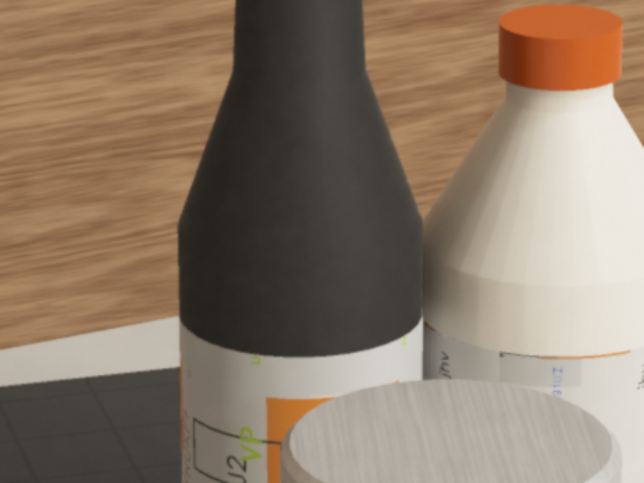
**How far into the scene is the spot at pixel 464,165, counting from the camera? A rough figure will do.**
Around 80 cm

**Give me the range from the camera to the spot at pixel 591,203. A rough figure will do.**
Around 78 cm

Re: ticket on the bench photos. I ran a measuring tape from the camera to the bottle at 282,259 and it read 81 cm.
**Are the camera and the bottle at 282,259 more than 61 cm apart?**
Yes

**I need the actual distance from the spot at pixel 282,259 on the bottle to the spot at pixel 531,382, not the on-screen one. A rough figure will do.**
Around 8 cm

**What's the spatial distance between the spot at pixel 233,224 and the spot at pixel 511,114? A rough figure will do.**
Around 8 cm

